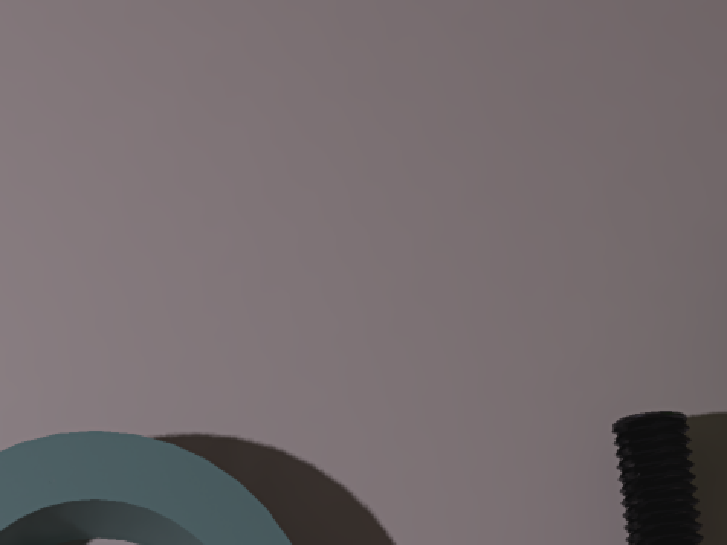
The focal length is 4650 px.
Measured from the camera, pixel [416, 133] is 1.224 metres away.
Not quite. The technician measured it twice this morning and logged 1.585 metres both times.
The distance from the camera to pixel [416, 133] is 1.585 metres.
